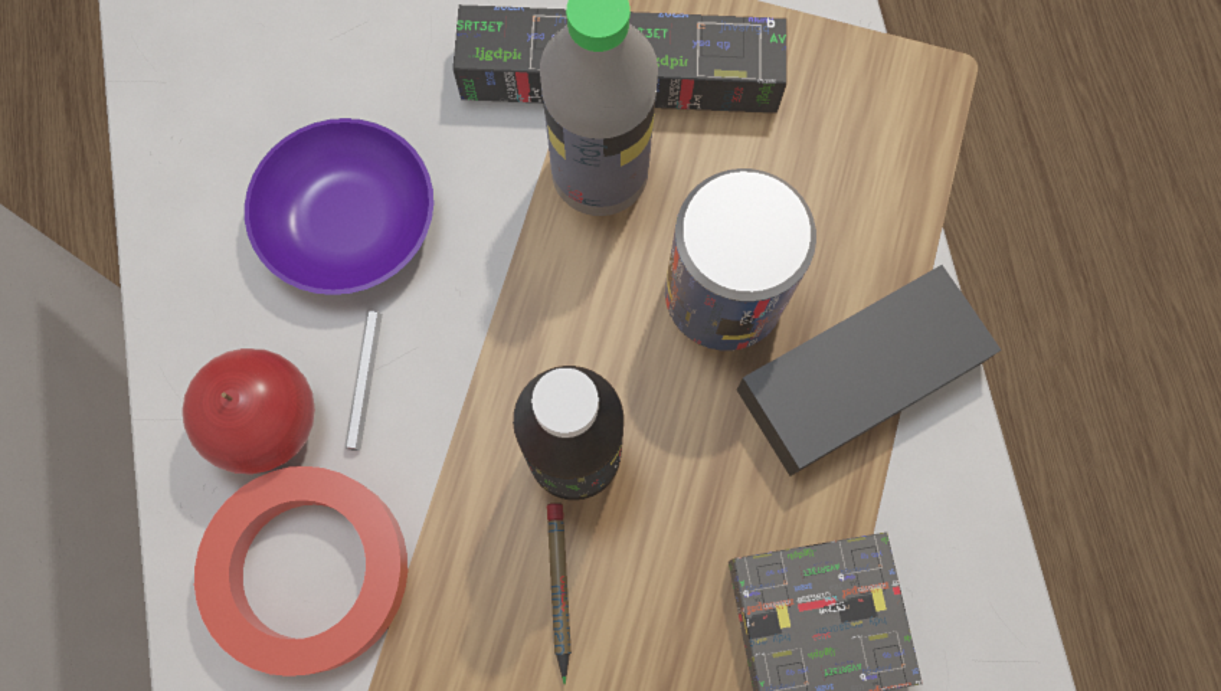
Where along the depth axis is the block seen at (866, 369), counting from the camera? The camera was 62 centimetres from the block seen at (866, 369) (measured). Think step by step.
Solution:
Distance = 62.0 cm, as given
Answer: 62.0 cm
